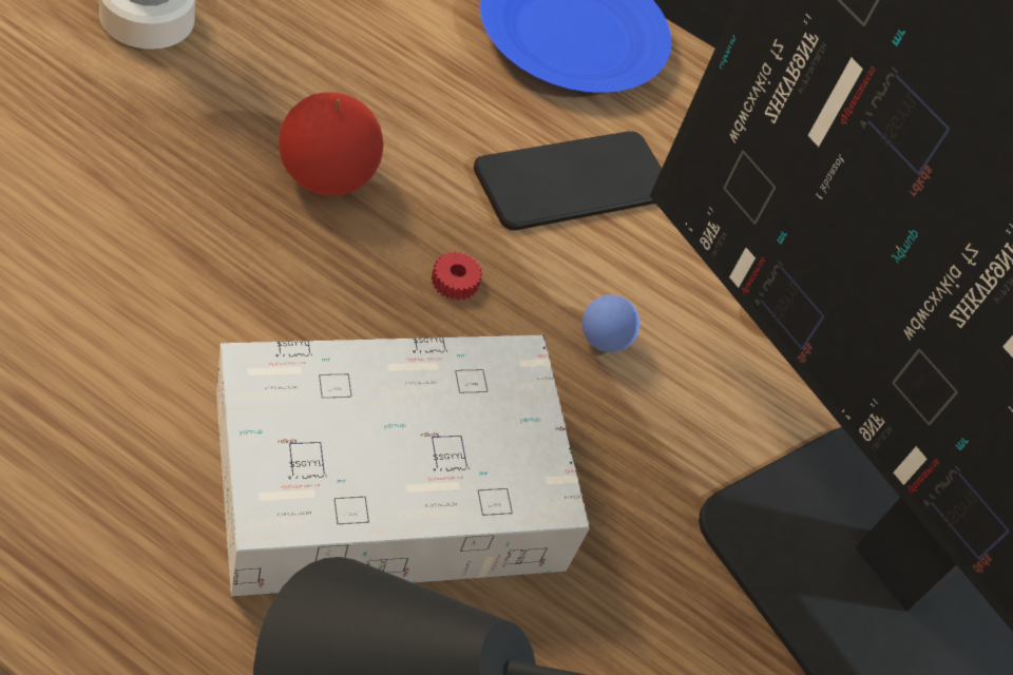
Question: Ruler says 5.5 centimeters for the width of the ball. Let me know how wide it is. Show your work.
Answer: True size = 5.5 cm (as stated)
No estimate is needed, so the answer is 5.5 cm.
